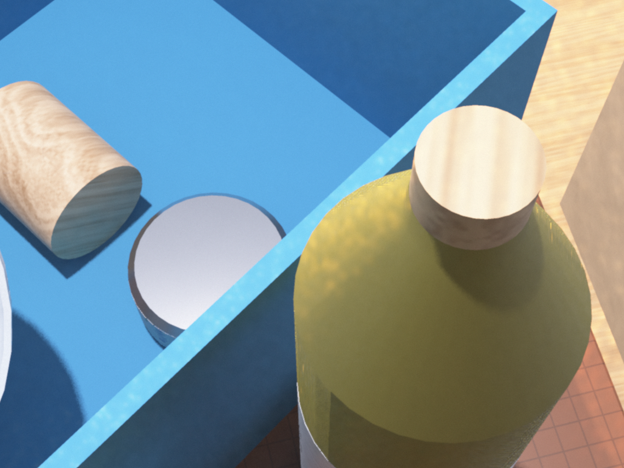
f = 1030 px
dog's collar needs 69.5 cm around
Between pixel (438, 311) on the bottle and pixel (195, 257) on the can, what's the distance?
Around 28.2 cm, point to point.
